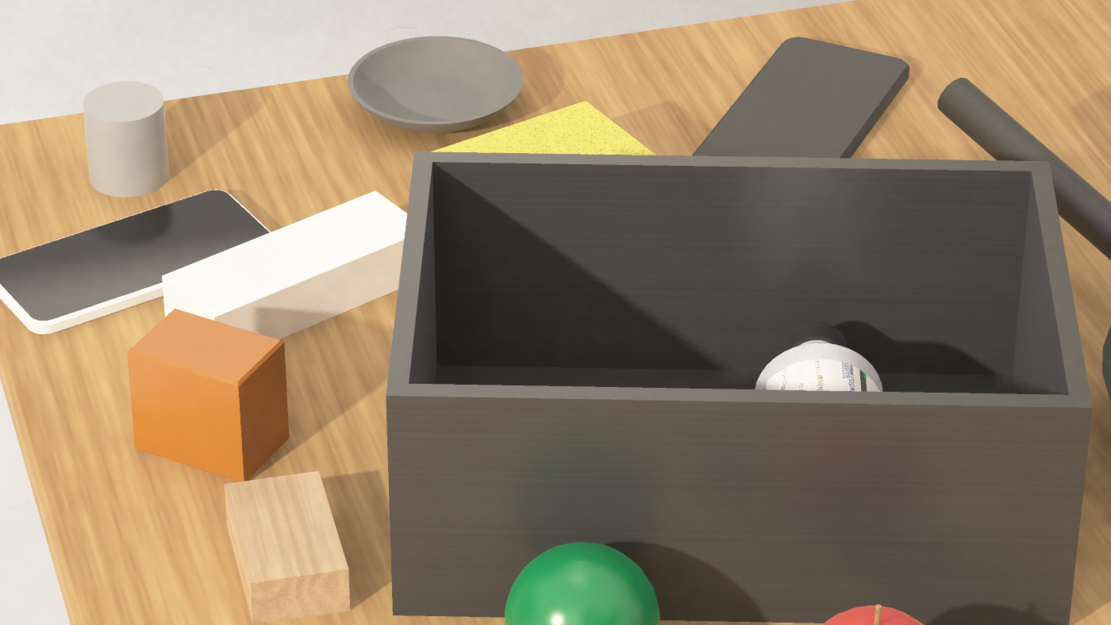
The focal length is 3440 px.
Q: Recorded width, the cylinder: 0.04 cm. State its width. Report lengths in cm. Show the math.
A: 0.04 cm can't be right, so I'll go by the picture.
Distance from the camera ≈ 181.3 cm
Endpoints: (86, 142), (165, 136)
Size in the image = √((165 − 86)² + (142 − 136)²) = 79 px
Actual size = distance from the camera × size in the image / focal length = 181.3 × 79 / 3440 = 4.2 cm
